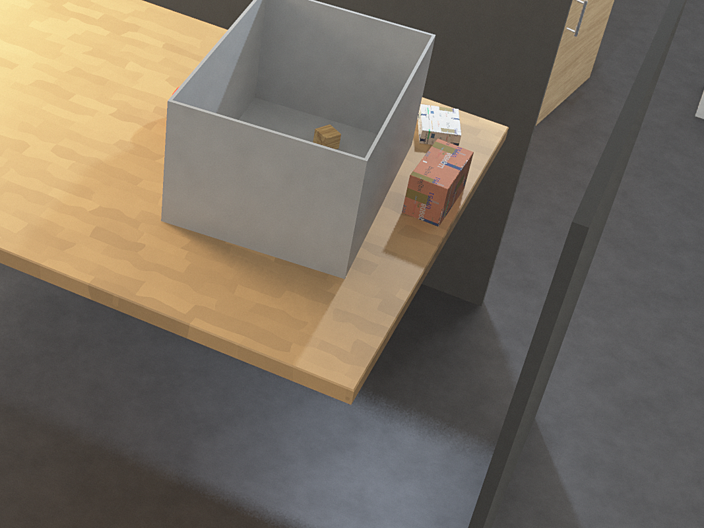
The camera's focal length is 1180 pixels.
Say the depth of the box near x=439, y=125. 6.9 ft.
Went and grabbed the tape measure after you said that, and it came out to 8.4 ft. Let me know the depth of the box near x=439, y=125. 8.4 ft.
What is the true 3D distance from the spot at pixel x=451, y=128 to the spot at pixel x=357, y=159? 1.9 ft.
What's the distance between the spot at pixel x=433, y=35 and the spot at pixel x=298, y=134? 1.2 ft.
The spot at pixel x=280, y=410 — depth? 10 ft.
